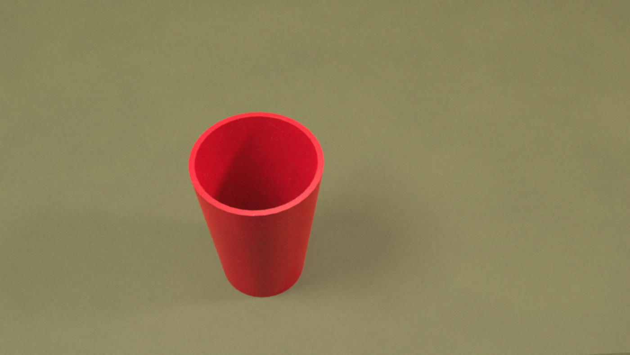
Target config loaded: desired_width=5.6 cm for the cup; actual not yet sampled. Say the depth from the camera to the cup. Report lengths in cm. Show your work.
Actual size ≈ 6.3 cm
Edge pixels: (206, 222), (320, 181)
Size in the image = √((320 - 206)² + (222 - 181)²) = 121 px
Focal length ≈ 780 px
Distance from the camera = focal length · actual size / size in the image = 780 · 6.3 / 121 = 40.6 cm
